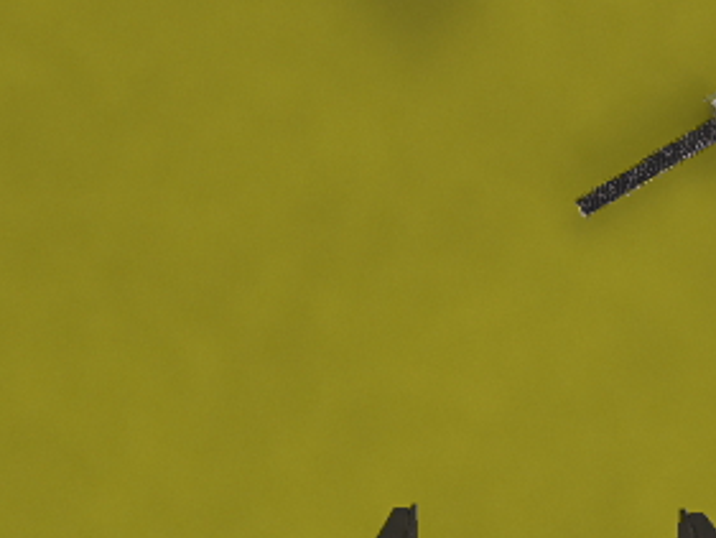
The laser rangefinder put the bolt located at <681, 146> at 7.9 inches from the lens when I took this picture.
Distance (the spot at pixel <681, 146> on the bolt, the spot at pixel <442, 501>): 5.1 inches.
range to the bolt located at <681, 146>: 7.9 inches.
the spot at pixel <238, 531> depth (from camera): 10.7 inches.
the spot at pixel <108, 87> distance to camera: 9 inches.
